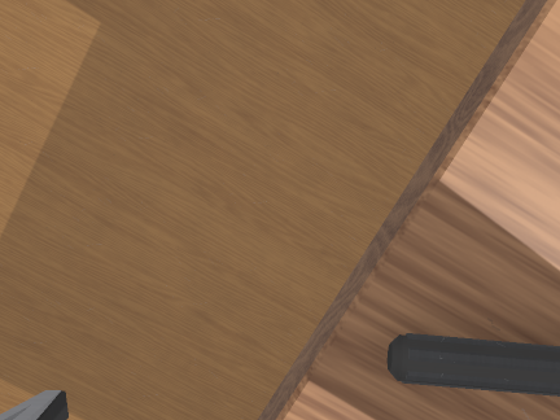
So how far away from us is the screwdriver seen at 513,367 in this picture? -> 173mm
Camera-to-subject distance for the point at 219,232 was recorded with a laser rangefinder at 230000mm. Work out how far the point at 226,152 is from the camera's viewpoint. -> 889mm
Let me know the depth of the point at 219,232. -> I think there's been a mix-up: it looks like 915mm, not 230000mm.
